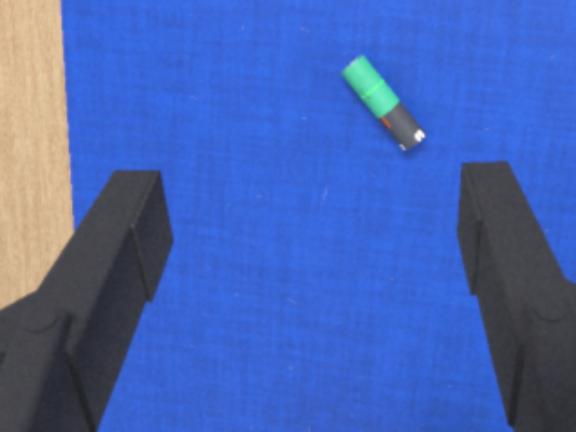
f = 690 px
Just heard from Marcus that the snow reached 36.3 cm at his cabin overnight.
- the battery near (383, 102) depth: 42.3 cm
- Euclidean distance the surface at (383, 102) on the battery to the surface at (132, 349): 28.8 cm
